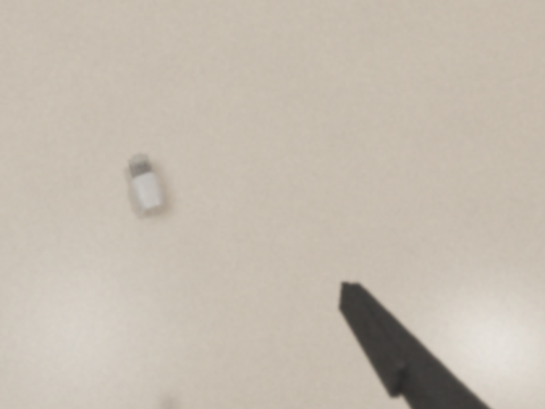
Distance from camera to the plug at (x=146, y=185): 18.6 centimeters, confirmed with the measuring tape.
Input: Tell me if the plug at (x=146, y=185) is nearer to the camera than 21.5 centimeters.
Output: Yes.
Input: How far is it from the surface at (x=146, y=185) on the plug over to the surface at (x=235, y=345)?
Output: 7.6 centimeters.
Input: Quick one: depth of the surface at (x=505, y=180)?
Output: 20.1 centimeters.
